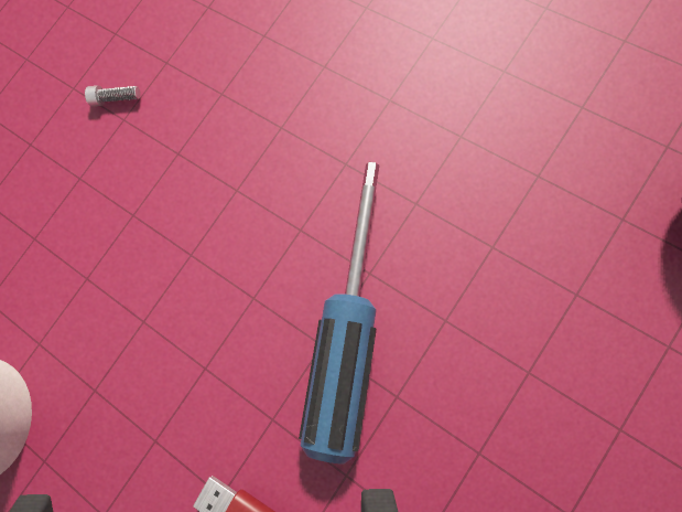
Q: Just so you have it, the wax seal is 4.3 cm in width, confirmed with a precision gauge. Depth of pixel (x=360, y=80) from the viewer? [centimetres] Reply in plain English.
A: 24.8 cm or so.
